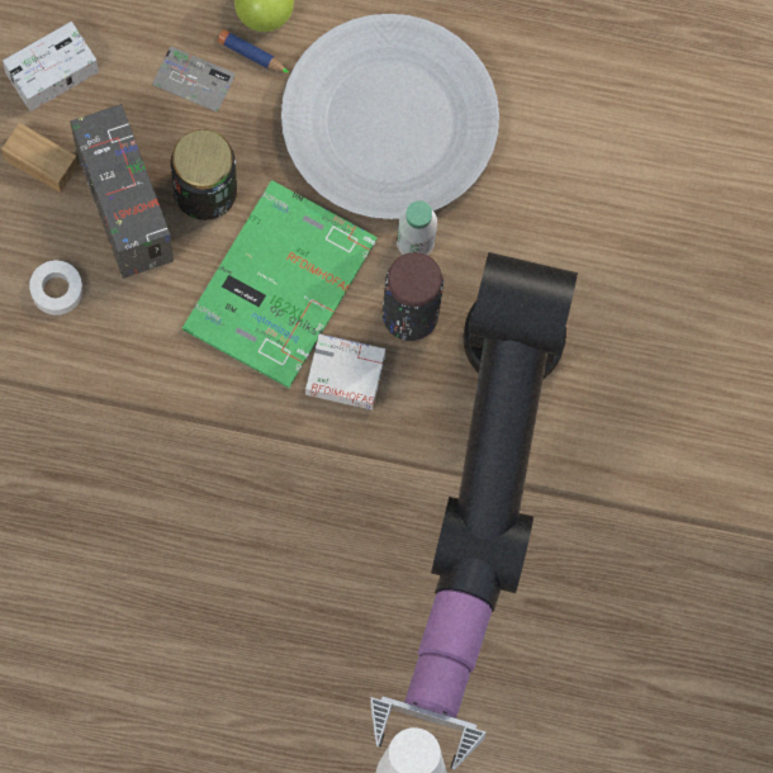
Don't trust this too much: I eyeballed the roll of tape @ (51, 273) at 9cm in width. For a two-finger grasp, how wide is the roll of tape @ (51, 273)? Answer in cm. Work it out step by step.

Distance ≈ 338.1 cm
Endpoints: (31, 288), (81, 288)
Apparent size = 81 − 31 = 50 px
Focal length ≈ 2890 px
Actual size = distance × apparent size / focal length = 338.1 × 50 / 2890 = 5.8 cm
